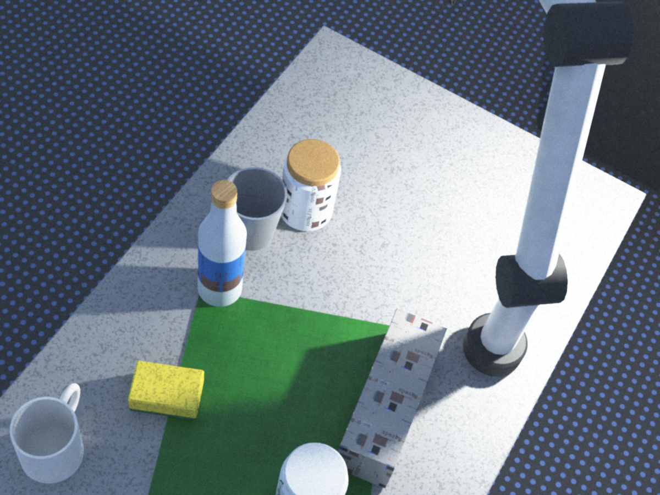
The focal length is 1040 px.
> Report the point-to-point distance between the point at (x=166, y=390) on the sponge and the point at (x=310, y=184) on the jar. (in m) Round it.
about 0.3m
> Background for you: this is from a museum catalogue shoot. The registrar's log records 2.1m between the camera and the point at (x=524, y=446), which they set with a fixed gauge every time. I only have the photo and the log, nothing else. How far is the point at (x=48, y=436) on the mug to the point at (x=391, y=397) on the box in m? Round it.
about 0.4m
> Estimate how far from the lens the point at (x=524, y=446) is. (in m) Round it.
2.1m
